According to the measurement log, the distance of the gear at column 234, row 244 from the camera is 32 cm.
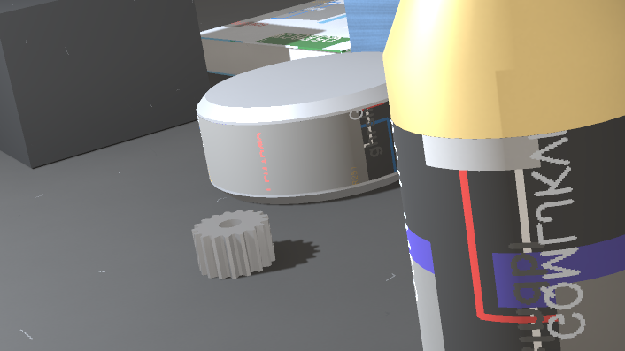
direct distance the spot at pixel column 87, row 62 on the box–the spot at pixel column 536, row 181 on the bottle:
33.7 cm
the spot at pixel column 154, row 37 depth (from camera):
49.9 cm
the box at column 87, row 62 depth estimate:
48.4 cm
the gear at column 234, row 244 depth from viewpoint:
32 cm
